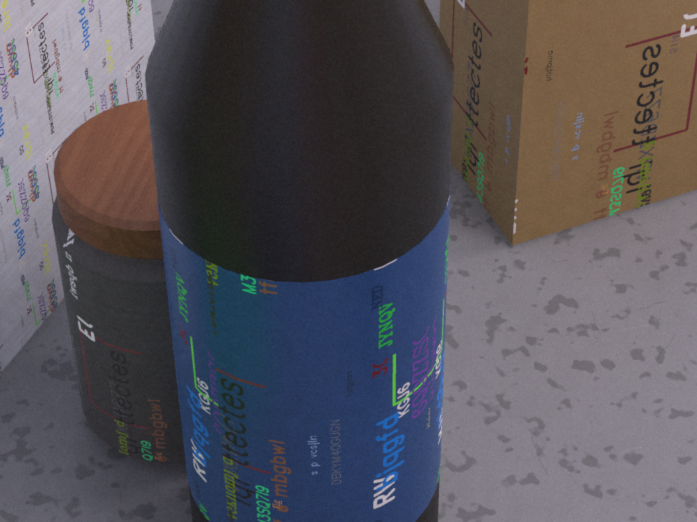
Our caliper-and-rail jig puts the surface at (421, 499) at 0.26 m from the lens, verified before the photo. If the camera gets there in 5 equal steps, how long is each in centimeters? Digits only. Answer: 5.2
